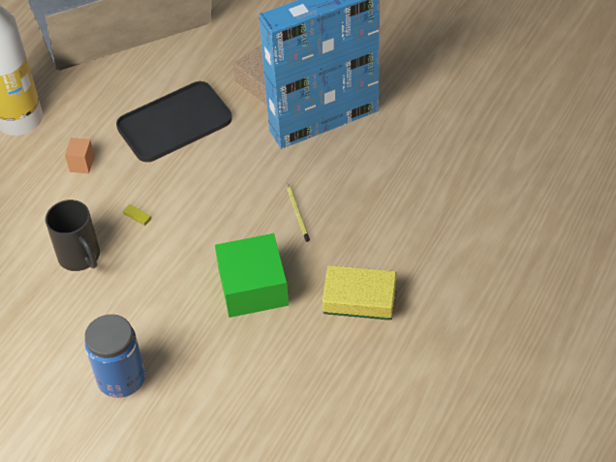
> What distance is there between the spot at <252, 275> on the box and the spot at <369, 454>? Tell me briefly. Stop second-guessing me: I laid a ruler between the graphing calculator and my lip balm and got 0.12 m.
My estimate is 0.35 m.
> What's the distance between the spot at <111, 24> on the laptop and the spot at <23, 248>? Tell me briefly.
About 0.47 m apart.
